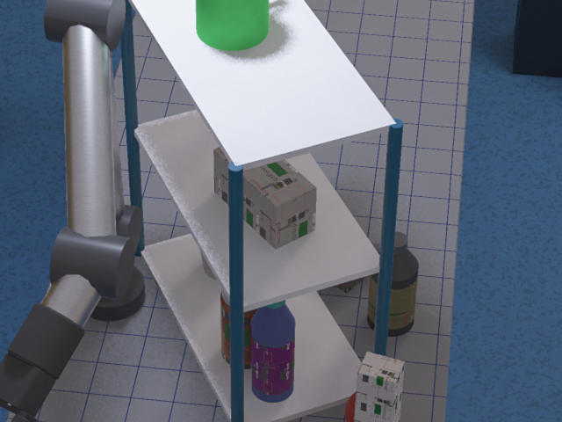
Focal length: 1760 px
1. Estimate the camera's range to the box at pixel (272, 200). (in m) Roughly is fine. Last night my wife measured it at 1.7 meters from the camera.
1.7
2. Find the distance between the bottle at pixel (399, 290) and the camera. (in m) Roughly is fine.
1.9
